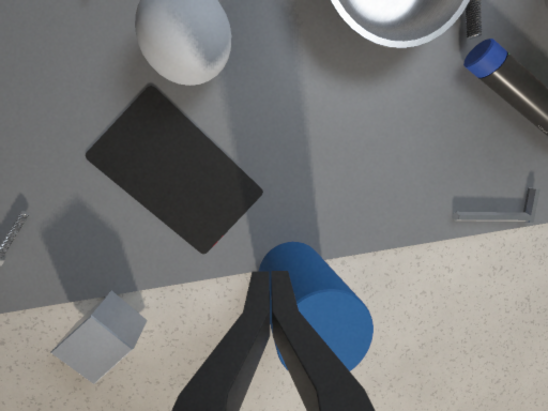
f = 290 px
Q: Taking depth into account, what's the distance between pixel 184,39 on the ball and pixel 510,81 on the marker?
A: 18.5 cm.
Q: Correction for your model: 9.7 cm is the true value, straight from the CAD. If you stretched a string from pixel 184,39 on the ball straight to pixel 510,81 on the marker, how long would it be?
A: 9.7 cm.
